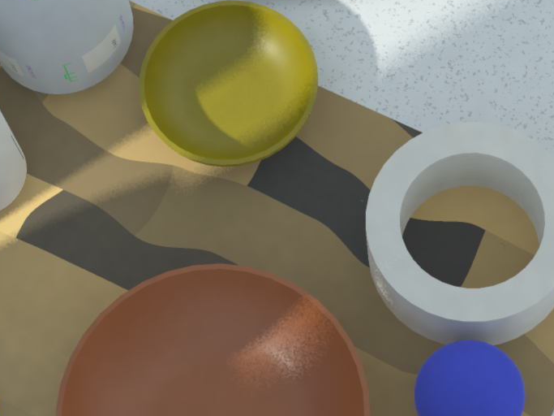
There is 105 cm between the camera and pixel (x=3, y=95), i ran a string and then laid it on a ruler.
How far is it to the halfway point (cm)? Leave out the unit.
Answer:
52.5
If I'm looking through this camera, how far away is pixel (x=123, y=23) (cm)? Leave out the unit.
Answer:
102.5
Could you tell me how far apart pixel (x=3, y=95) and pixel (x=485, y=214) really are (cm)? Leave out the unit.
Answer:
28.7
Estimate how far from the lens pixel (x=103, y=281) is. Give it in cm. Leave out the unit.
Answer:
100.5
